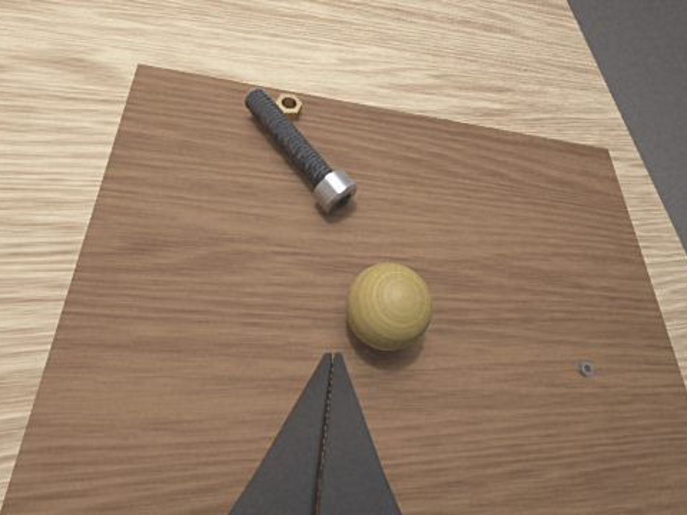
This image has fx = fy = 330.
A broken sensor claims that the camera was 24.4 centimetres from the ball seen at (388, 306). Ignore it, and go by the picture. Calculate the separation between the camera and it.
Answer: 19 centimetres
